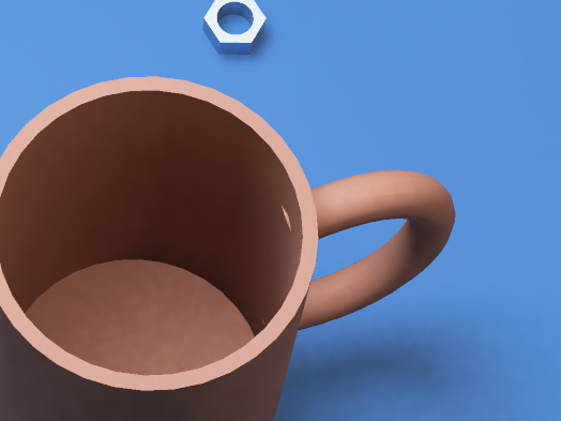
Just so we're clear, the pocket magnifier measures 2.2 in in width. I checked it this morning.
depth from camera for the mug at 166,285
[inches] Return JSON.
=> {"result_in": 24.1}
